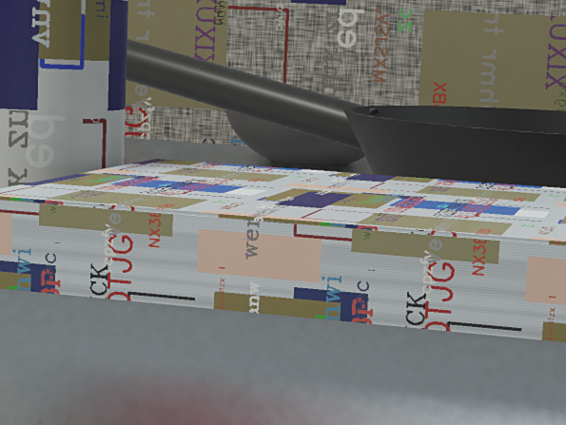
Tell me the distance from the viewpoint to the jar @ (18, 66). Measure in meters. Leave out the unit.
0.486
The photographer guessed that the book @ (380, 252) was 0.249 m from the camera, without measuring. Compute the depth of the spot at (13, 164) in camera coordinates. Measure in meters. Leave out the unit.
0.49
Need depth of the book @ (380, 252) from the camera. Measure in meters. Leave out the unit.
0.376
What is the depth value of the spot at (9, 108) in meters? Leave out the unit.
0.488
